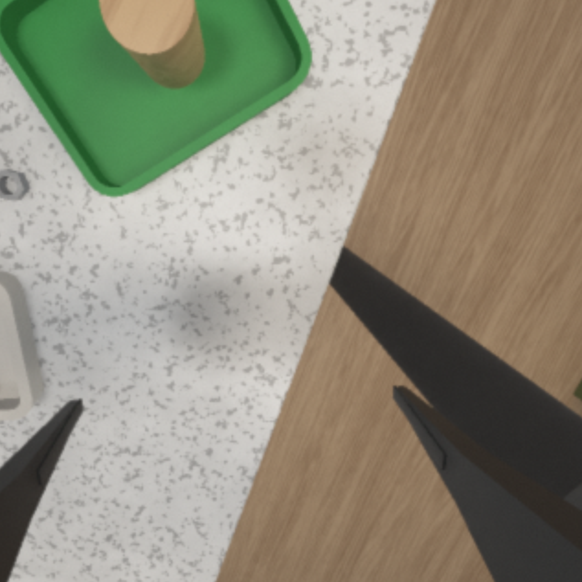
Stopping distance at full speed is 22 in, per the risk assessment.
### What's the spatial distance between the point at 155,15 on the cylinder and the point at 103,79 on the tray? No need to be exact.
3 in

